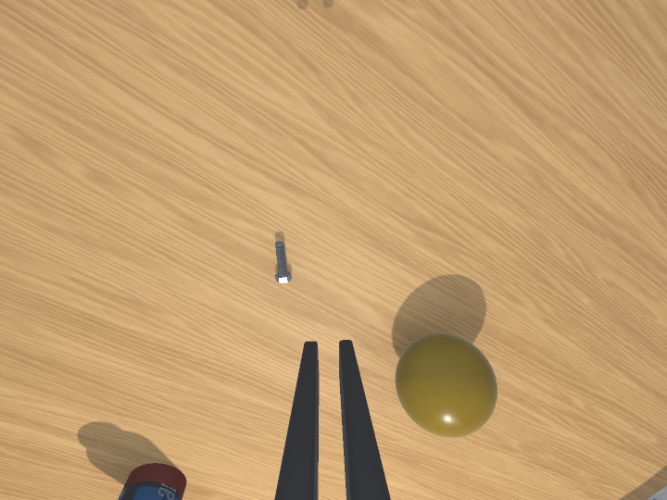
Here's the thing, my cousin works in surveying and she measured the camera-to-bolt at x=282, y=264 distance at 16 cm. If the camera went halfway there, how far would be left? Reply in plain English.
Going by the figure you gave, it's 8 cm.

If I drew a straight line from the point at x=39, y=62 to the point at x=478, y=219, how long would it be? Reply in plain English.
19.4 cm

